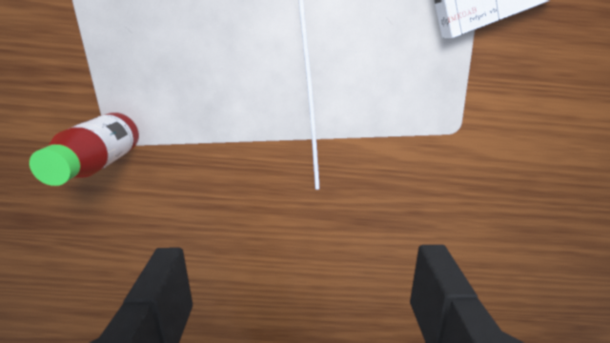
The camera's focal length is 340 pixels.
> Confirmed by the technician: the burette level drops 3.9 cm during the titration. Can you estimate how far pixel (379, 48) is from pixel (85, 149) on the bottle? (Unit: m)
0.283 meters
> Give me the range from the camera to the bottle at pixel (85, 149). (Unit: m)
0.283 meters
